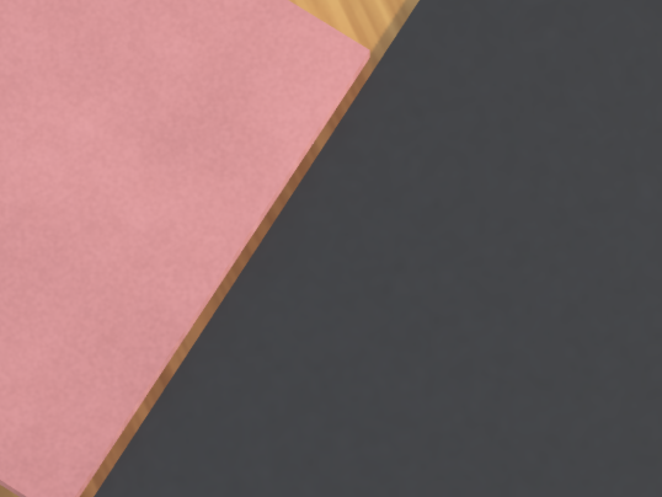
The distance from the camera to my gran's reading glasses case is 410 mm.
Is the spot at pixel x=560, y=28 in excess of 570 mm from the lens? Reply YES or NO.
YES
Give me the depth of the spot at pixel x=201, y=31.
around 677 mm
